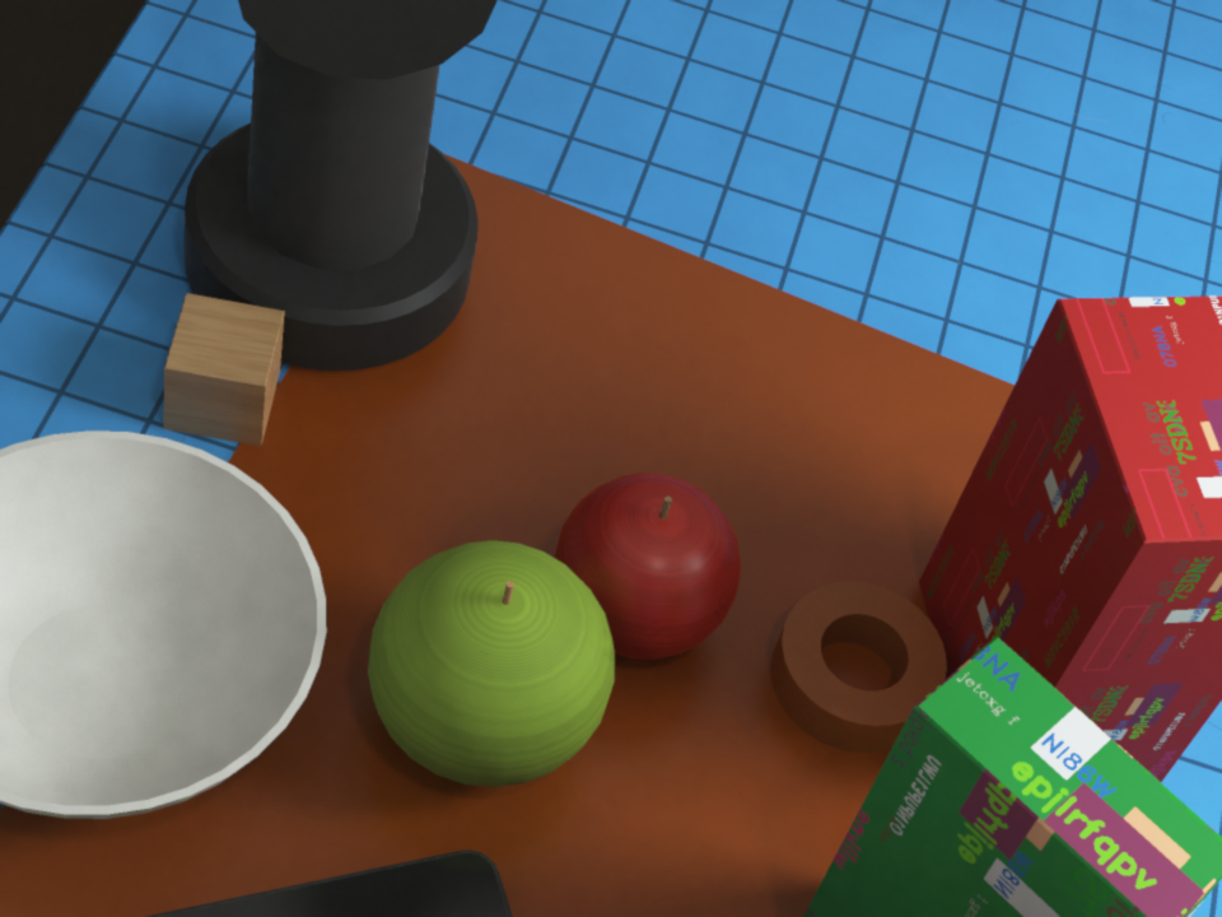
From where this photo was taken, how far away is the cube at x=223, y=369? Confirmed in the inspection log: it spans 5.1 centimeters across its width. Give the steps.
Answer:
Physical size = 5.1 cm (as stated)
Edge pixels: (167, 359), (276, 379)
Size in the image = sqrt((276 - 167)**2 + (379 - 359)**2) = 111 px
Focal length ~ 2260 px
Distance = focal length * physical size / size in the image = 2260 * 5.1 / 111 = 103.8 cm
